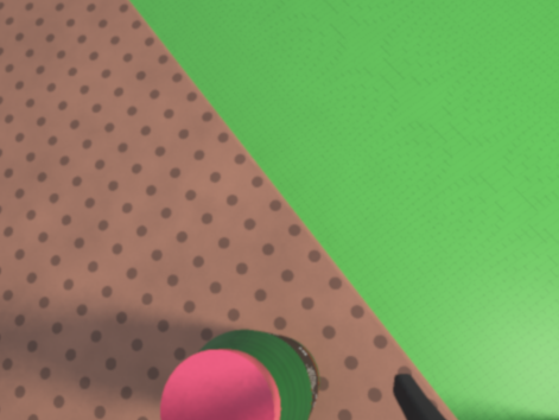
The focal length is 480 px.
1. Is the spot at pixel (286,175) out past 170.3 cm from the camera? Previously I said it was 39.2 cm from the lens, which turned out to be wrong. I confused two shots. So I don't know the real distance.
no
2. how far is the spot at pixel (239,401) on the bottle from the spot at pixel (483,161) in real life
roughly 102.8 cm
